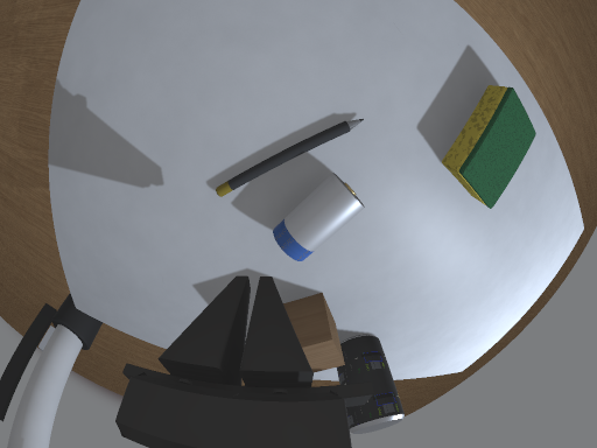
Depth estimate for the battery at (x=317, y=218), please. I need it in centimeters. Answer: 15.3 cm.
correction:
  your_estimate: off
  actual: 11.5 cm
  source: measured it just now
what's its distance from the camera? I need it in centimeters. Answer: 11.5 cm.
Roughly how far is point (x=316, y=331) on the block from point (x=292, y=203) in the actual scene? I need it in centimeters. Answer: 8.5 cm.
